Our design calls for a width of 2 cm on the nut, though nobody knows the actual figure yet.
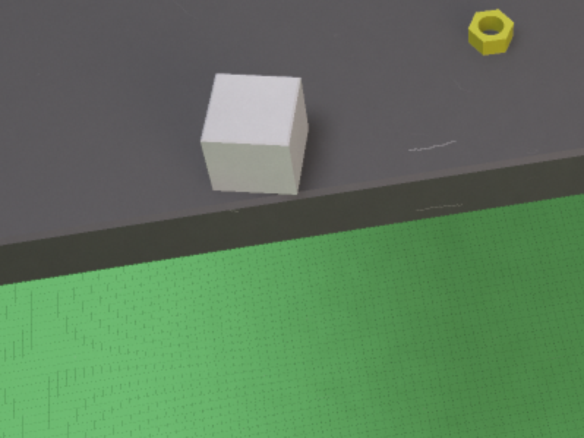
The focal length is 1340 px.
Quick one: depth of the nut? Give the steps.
Actual size ≈ 1.8 cm
Opposite edges: (469, 32), (513, 32)
Apparent size = 513 − 469 = 44 px
Distance = focal length × actual size ÷ apparent size = 1340 × 1.8 ÷ 44 = 54.8 cm
